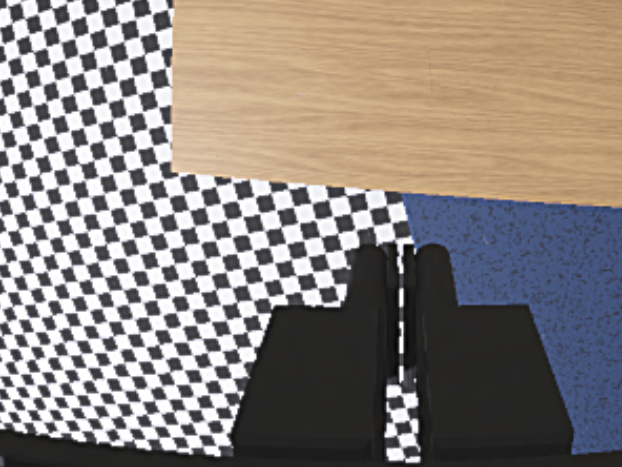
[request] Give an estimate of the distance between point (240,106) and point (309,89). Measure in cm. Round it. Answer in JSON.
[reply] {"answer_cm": 4}
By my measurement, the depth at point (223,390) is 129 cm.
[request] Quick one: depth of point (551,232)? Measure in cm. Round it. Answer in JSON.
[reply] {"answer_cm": 38}
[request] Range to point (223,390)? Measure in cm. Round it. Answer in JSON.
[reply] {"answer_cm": 129}
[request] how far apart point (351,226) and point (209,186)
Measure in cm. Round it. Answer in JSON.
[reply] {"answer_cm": 25}
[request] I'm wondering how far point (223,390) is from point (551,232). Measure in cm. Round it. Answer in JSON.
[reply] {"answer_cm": 101}
